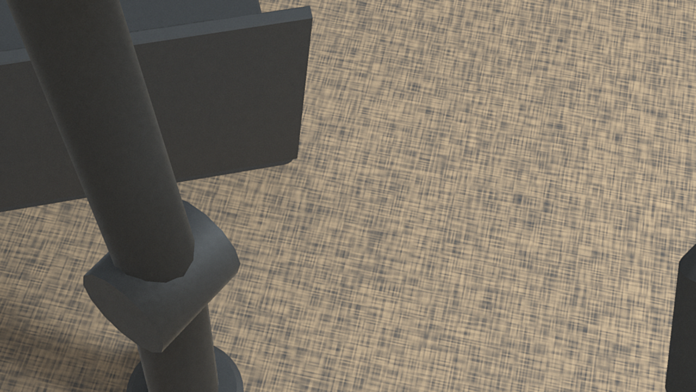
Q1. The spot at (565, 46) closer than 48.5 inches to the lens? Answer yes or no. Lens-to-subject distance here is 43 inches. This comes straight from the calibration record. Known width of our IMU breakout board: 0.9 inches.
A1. Yes

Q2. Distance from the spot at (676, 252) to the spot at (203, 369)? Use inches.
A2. 15.8 inches

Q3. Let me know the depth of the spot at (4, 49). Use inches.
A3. It's 41.5 inches away.

